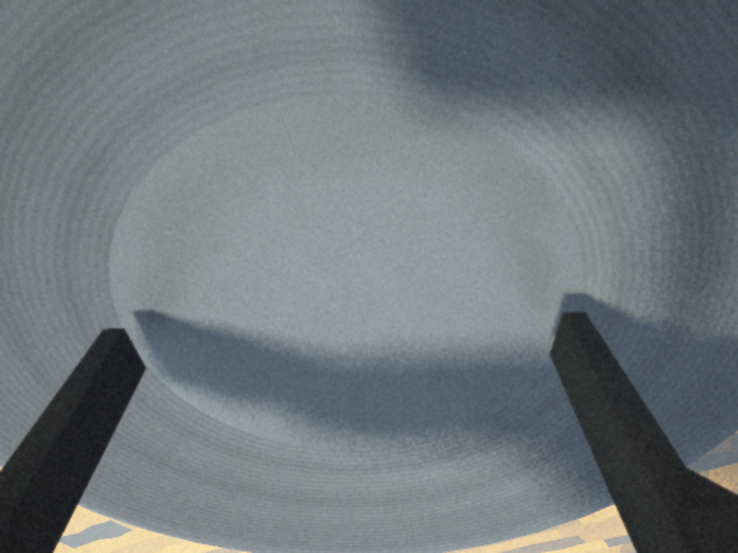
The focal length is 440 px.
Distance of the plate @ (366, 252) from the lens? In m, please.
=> 0.104 m
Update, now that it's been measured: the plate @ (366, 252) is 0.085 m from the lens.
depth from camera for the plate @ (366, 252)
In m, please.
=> 0.085 m
